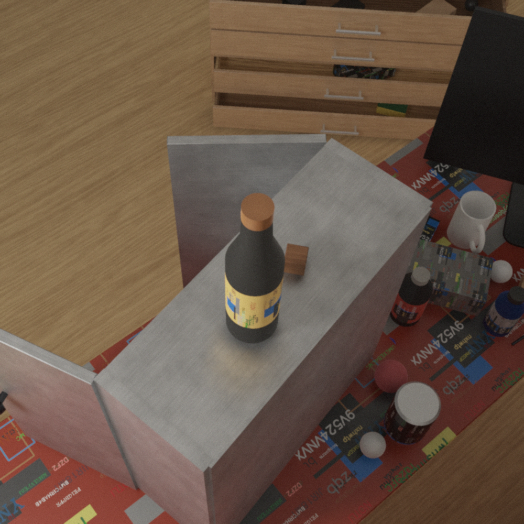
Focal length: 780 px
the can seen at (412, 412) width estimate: 0.07 m.
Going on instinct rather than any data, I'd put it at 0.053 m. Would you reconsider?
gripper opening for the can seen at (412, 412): 0.07 m.
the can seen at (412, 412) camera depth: 1.226 m.
